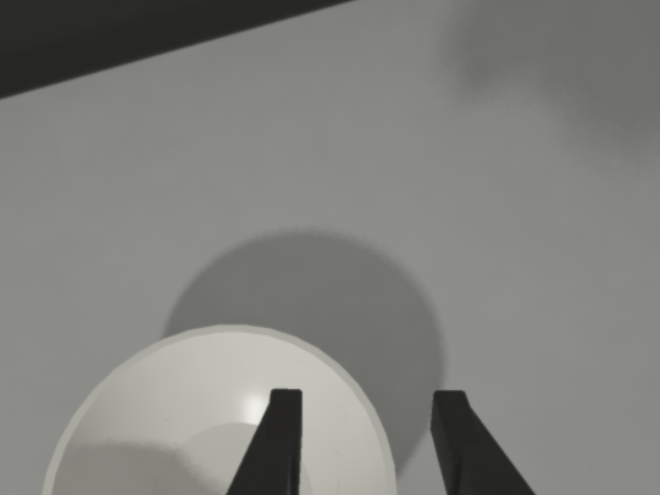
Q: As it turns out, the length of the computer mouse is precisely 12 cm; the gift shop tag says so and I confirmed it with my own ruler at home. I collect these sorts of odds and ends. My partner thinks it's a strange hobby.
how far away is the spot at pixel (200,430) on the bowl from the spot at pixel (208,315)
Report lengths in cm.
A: 5.2 cm
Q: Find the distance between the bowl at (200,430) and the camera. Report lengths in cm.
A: 22.9 cm
